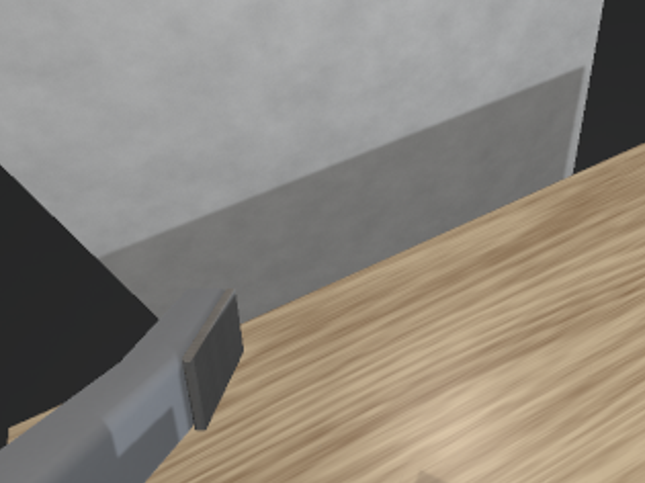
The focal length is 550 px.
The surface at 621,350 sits 39.8 cm from the camera.
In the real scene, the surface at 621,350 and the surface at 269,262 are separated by 62.3 cm, point to point.
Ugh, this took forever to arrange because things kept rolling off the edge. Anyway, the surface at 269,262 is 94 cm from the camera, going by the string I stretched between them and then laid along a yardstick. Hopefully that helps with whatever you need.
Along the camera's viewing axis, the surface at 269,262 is 94 cm out.
